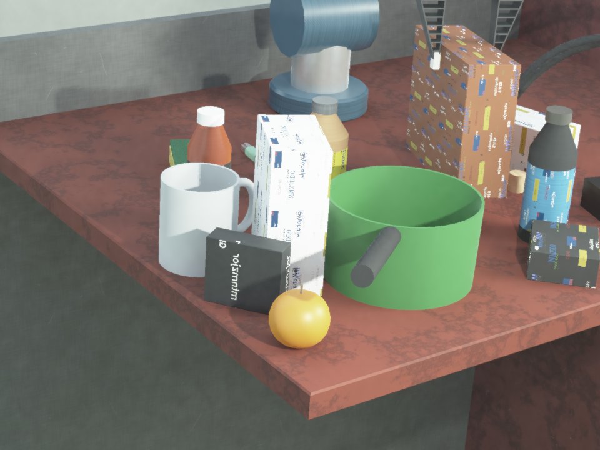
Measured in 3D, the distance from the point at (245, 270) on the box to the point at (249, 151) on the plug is 0.42 meters.
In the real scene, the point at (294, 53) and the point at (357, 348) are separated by 0.66 meters, point to point.
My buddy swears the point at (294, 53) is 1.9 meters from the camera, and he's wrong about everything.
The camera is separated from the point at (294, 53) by 1.96 meters.
